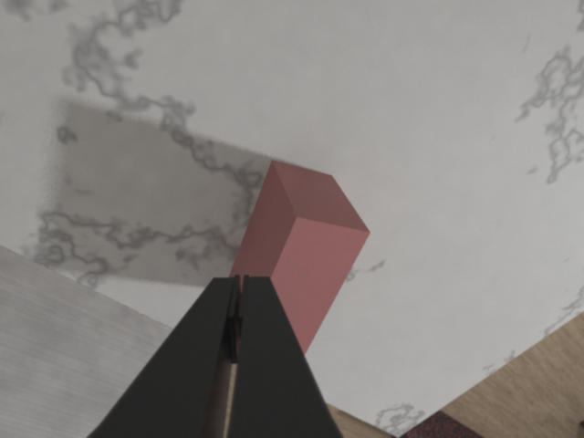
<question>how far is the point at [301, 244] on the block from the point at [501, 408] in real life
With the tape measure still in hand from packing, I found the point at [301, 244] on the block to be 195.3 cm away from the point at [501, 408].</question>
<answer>195.3 cm</answer>
